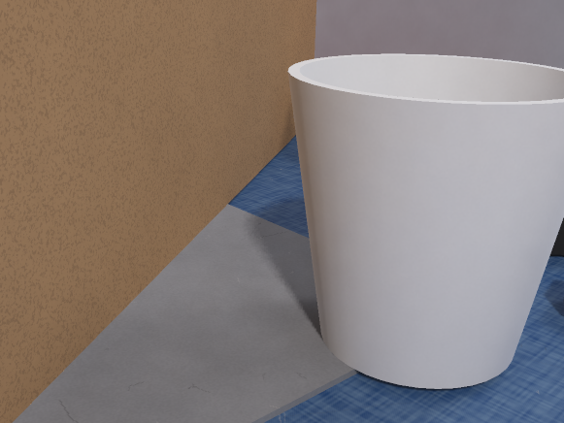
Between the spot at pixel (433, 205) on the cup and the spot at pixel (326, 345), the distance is 6.5 cm.
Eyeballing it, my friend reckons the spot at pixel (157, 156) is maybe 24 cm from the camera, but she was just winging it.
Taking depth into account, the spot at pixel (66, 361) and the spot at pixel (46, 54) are 8.3 cm apart.
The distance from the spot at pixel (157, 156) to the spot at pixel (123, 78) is 3.8 cm.
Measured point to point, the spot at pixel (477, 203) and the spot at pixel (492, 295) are 2.8 cm apart.
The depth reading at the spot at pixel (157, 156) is 23.9 cm.
